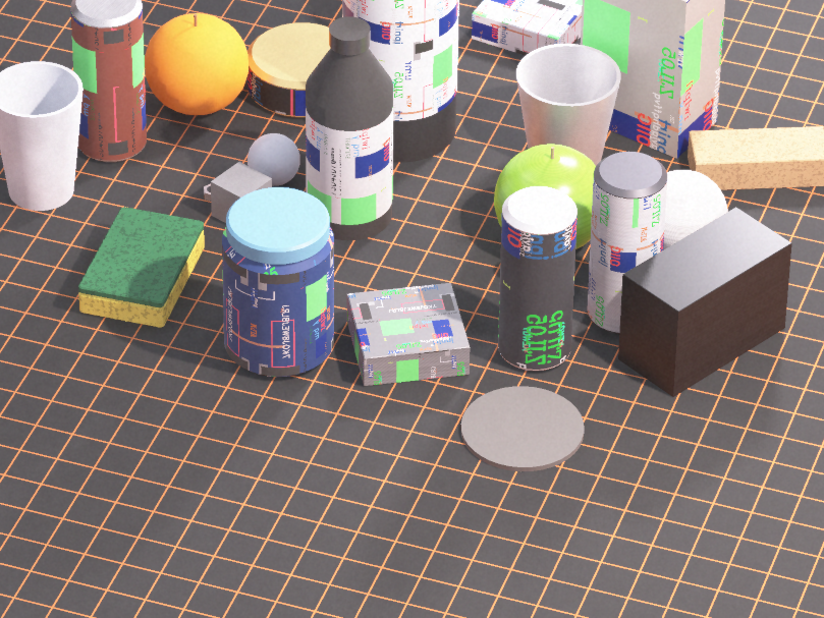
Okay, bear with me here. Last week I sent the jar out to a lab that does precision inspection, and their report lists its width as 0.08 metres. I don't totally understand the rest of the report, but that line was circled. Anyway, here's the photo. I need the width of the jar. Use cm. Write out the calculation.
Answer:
Real span = 8.0 cm (as stated)
Answer: 8.0 cm
